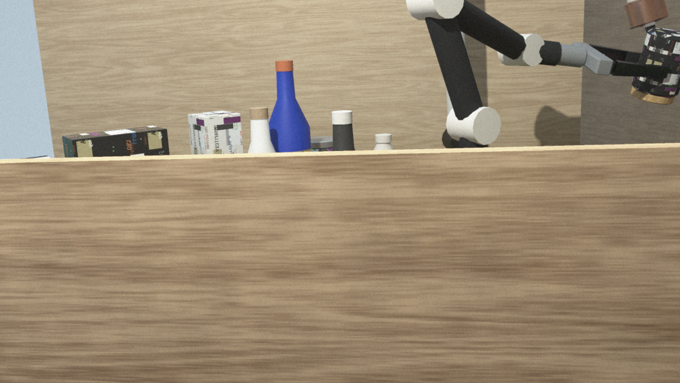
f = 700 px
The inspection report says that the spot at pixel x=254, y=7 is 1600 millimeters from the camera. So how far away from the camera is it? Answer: 1600 millimeters
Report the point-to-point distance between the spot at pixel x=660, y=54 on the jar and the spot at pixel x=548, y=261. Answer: about 888 millimeters
